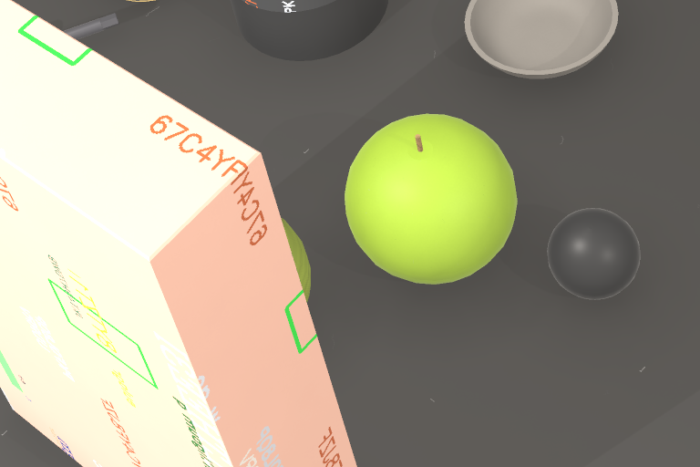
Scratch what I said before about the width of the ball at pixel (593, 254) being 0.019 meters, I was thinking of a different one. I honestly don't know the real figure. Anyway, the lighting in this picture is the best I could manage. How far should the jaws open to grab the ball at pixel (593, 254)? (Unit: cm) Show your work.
Depth ≈ 84.4 cm
Endpoints: (552, 274), (634, 233)
Size in the image = √((634 − 552)² + (274 − 233)²) = 92 px
Focal length ≈ 1820 px
True size = depth × size in the image / focal length = 84.4 × 92 / 1820 = 4.3 cm
